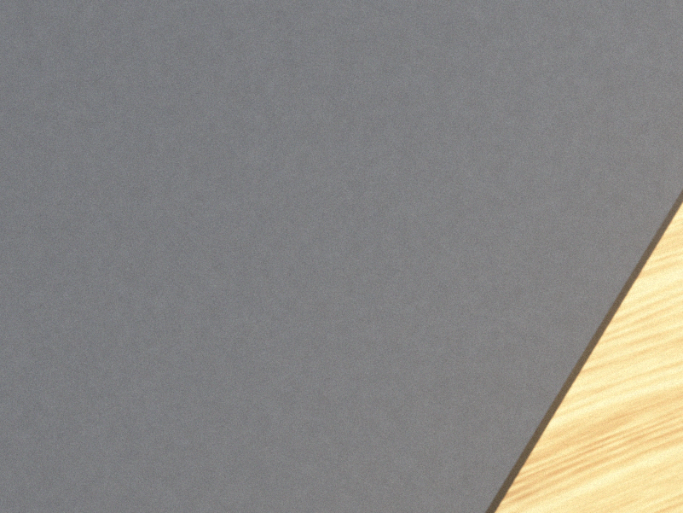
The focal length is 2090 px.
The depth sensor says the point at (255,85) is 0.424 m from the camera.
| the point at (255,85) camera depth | 0.424 m |
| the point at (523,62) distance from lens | 0.577 m |
